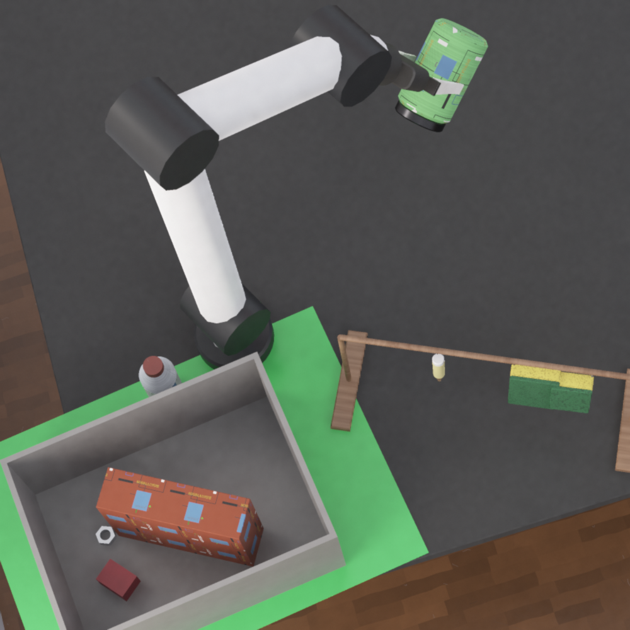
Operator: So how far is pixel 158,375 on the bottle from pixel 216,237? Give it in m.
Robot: 0.34 metres
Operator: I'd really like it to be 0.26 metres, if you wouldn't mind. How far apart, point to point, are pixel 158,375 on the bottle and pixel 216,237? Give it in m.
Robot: 0.34 metres
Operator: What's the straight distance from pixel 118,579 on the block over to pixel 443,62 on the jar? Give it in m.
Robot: 0.89 metres
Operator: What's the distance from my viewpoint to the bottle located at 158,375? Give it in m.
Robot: 2.48 metres
